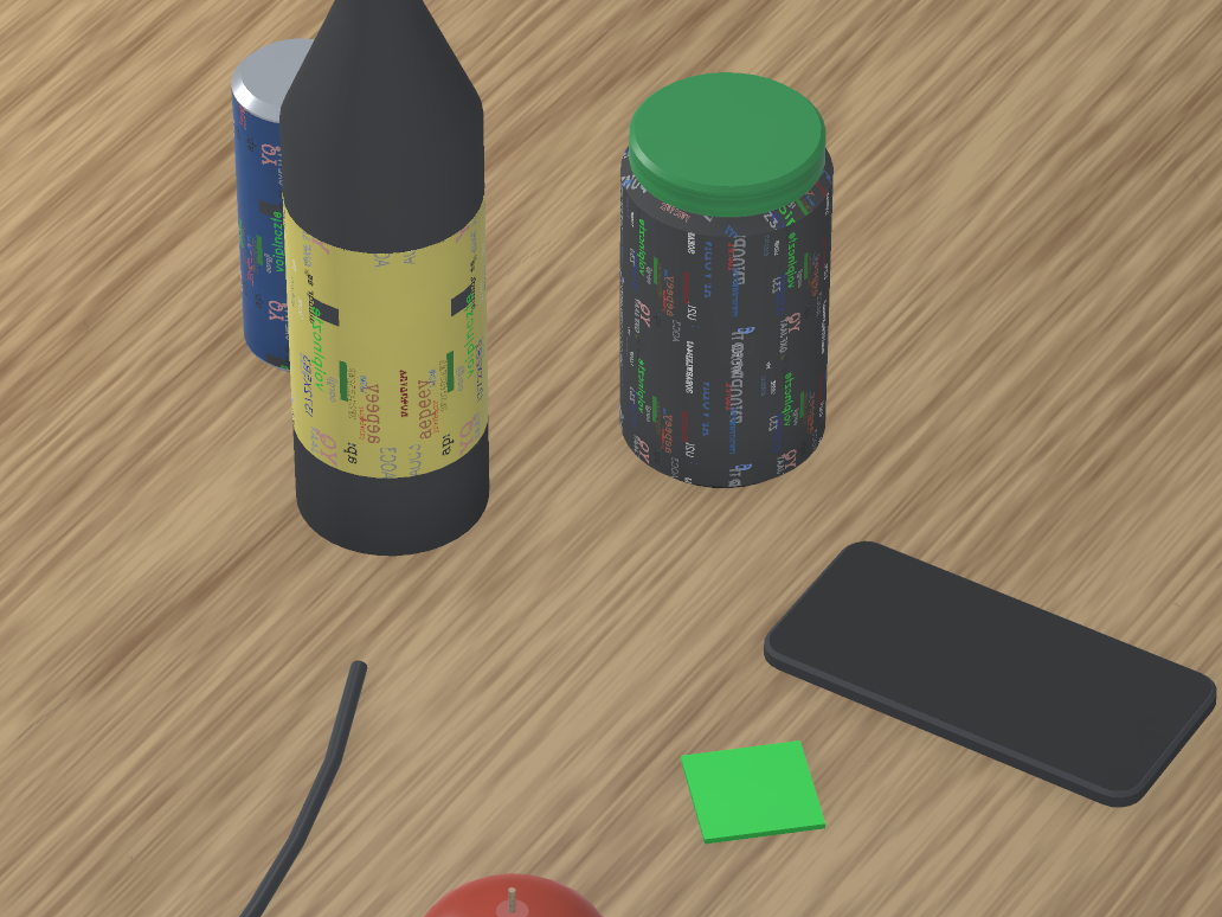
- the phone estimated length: 0.16 meters.
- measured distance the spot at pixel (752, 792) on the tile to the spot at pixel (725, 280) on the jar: 0.2 meters.
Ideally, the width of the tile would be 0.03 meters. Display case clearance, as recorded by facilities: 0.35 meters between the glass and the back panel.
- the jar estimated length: 0.16 meters.
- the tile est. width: 0.05 meters.
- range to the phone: 2.31 meters.
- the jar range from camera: 2.33 meters.
